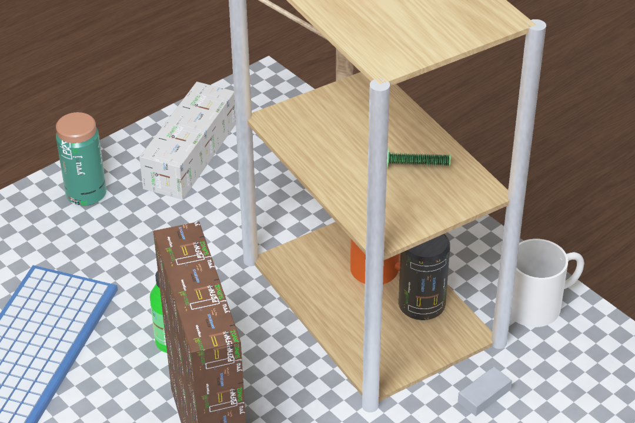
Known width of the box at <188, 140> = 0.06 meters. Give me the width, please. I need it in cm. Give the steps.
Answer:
Physical size = 6.0 cm (as stated)
There's nothing to calculate: the width is 6.0 cm.
